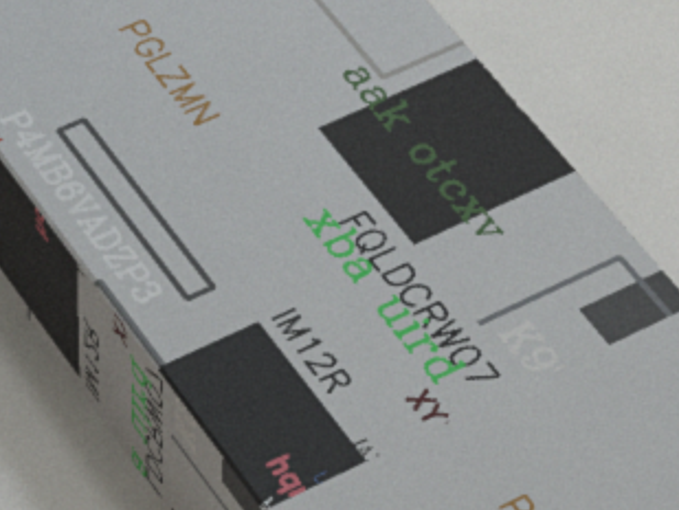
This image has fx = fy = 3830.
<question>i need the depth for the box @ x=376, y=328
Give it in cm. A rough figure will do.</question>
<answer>roughly 75 cm</answer>
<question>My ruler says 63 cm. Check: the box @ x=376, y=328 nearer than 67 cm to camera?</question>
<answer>yes</answer>
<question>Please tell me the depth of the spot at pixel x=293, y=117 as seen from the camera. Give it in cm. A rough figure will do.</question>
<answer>roughly 66 cm</answer>
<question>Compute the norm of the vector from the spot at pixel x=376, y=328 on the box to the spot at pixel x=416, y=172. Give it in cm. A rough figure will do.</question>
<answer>roughly 4 cm</answer>
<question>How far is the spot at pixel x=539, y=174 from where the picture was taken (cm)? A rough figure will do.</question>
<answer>roughly 65 cm</answer>
